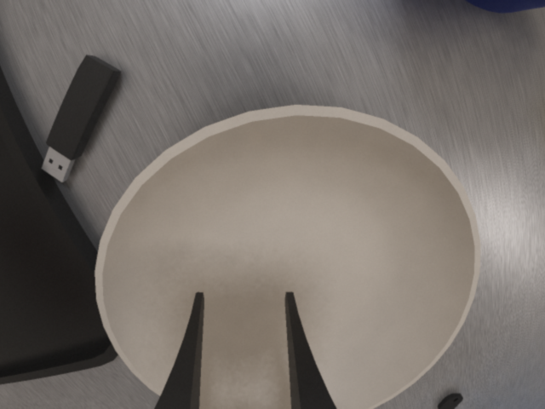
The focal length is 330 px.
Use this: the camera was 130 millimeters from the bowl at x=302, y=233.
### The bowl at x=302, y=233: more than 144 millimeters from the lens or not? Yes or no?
no

